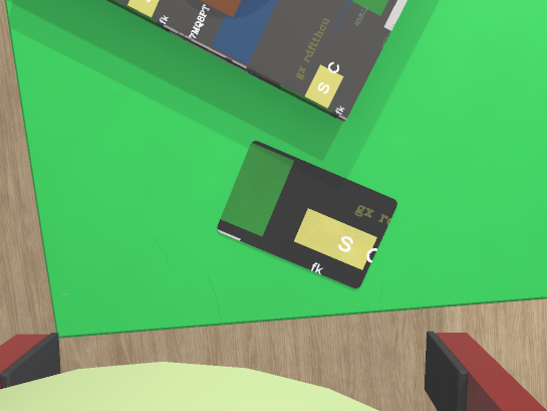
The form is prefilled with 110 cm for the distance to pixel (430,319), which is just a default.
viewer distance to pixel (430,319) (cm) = 121.2
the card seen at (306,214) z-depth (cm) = 27.3
